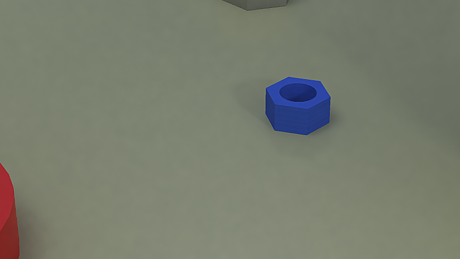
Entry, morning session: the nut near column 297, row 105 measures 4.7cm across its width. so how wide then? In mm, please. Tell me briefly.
Based on your figure, 47 millimetres.
